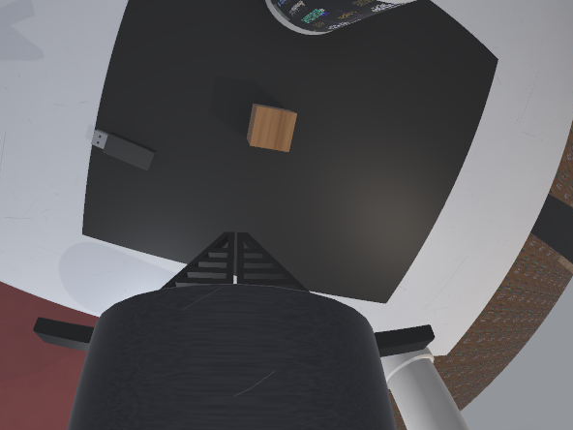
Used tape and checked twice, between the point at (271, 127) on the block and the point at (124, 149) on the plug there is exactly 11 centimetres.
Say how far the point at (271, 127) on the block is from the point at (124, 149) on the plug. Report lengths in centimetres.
11 centimetres

